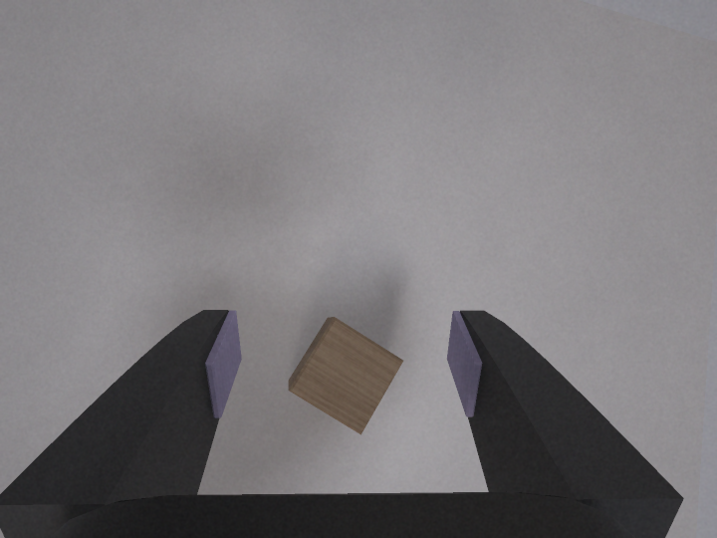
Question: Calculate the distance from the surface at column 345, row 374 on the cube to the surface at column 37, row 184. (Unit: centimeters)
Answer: 16.1 centimetres

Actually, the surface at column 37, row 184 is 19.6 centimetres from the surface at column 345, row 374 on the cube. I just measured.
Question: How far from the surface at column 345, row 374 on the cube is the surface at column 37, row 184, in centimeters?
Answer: 19.6 centimetres

